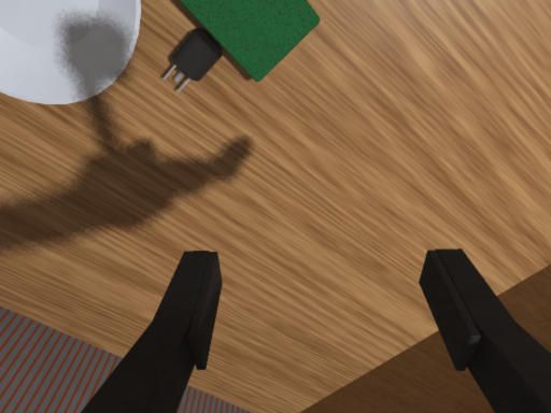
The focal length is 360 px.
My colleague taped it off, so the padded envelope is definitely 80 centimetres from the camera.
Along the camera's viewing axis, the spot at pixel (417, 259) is 37.7 centimetres out.
